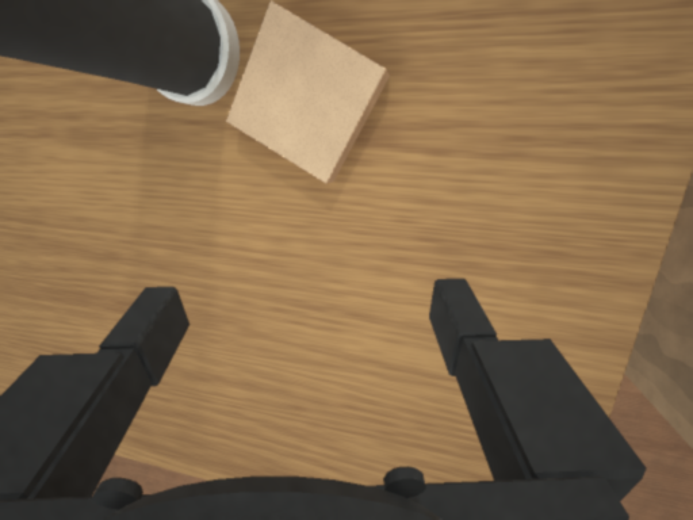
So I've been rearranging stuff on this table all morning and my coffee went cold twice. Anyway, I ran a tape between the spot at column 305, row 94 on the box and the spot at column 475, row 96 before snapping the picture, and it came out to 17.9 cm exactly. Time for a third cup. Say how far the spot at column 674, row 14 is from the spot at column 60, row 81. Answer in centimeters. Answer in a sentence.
I get 70.2cm.
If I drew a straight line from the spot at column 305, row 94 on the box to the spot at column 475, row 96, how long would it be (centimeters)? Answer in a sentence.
I get 17.9cm.
